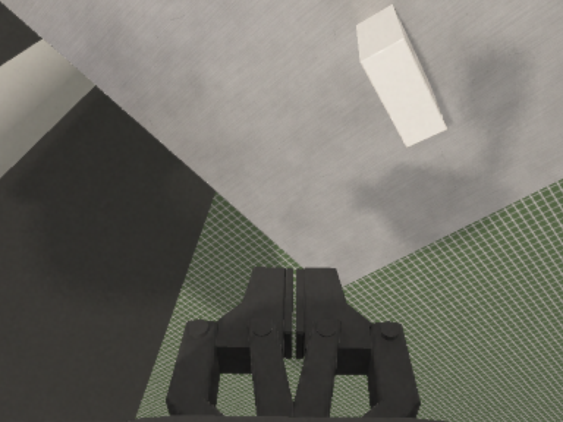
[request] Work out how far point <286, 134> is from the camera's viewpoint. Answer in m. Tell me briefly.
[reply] The camera is separated from point <286, 134> by 0.351 metres.
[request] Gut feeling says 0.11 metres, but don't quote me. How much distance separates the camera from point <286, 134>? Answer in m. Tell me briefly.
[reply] Point <286, 134> is at a depth of 0.351 metres.
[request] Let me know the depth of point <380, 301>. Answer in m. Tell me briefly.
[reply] The distance from the camera to point <380, 301> is 1.449 metres.
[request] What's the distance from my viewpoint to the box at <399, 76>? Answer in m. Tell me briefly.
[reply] Seen from the camera, the box at <399, 76> lies at a depth of 0.246 metres.
